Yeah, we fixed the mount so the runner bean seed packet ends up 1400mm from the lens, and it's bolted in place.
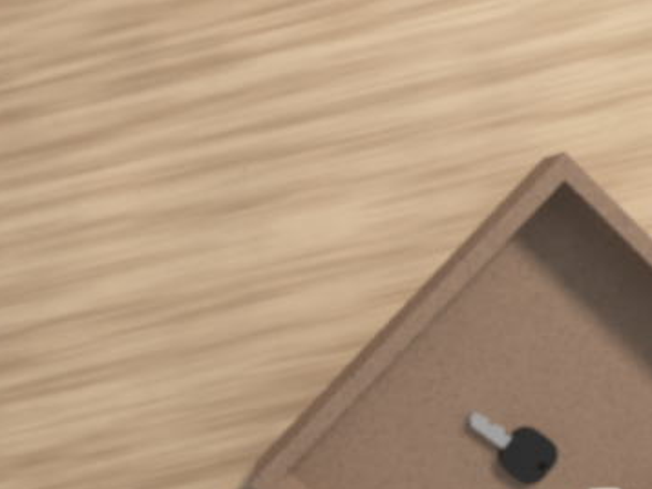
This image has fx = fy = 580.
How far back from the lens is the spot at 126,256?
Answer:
around 242mm
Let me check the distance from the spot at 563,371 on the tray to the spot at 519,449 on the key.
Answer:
around 38mm
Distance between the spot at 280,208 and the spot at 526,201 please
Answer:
around 97mm
